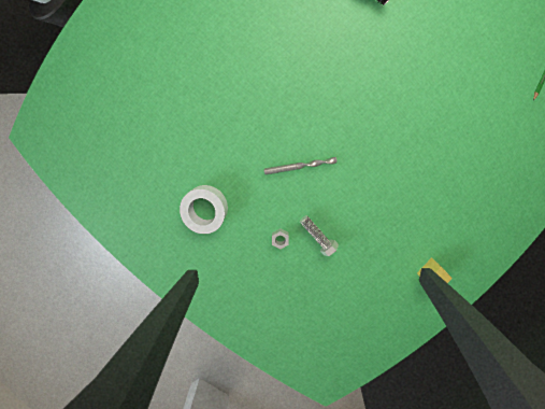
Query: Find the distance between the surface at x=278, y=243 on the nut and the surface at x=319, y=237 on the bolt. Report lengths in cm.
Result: Looks like 4.8 centimetres.
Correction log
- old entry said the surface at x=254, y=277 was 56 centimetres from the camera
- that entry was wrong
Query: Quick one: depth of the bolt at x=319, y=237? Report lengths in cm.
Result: Close to 32.3 centimetres.
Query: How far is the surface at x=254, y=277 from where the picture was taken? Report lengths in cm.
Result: The depth is 35.8 centimetres.
